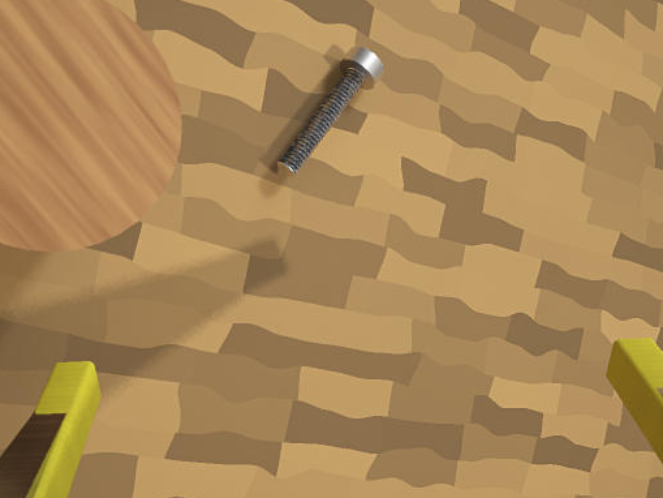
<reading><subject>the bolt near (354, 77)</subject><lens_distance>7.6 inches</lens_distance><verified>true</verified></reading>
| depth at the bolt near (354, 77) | 7.6 inches |
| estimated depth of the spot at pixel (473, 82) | 8.9 inches |
